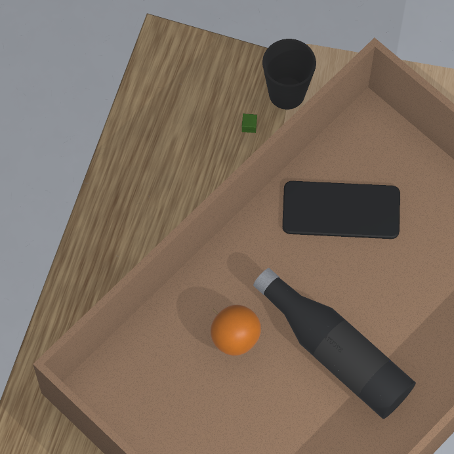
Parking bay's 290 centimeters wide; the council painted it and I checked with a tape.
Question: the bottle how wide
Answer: About 6 centimeters across.

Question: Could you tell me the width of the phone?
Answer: 7 centimeters wide.

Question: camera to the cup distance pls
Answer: The cup sits about 250 centimeters away.

